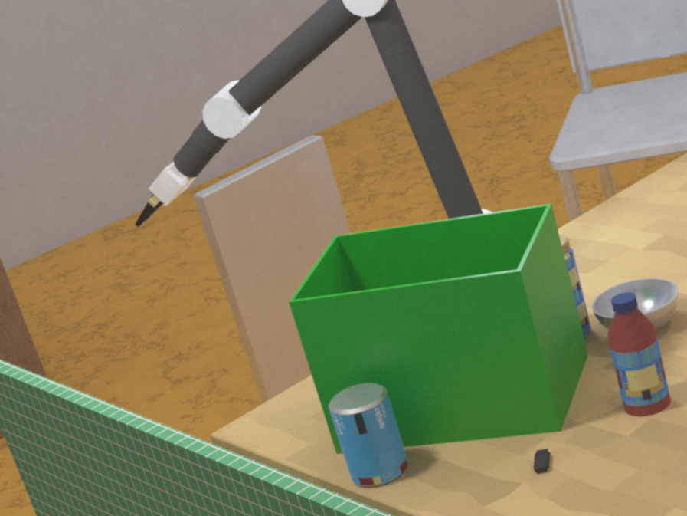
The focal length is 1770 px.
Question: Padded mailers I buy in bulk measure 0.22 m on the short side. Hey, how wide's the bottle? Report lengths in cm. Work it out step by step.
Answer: Distance ≈ 213.2 cm
Endpoints: (613, 359), (658, 348)
Span in the image = √((658 - 613)² + (359 - 348)²) = 46 px
Actual span = distance · span in the image / focal length = 213.2 · 46 / 1770 = 5.5 cm
